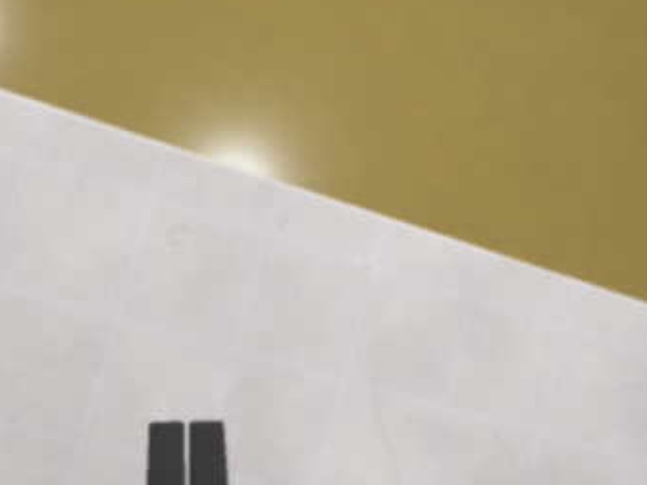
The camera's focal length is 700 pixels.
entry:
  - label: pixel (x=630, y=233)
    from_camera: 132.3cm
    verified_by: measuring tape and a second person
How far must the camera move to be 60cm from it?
72.3cm
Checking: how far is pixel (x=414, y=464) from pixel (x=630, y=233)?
116.8cm
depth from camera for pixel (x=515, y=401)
28.6cm
